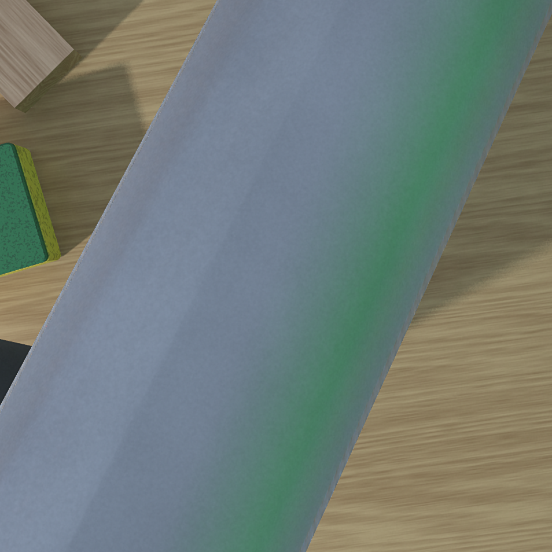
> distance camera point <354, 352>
209 mm
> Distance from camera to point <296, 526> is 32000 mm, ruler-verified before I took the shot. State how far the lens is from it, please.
Roughly 208 mm. The 32000 mm figure must have the wrong number or unit.
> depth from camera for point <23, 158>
552 mm
